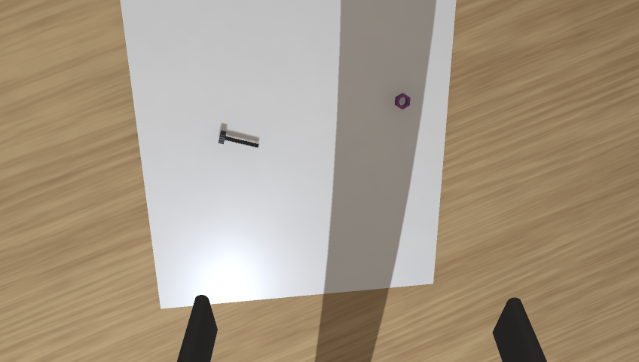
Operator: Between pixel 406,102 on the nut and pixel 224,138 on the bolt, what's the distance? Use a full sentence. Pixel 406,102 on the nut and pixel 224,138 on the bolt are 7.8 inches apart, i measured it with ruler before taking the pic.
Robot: A straight line from pixel 406,102 on the nut to pixel 224,138 on the bolt would be 7.8 inches long.
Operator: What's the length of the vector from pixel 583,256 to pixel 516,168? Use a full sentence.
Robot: From pixel 583,256 to pixel 516,168 it is 6.8 inches.
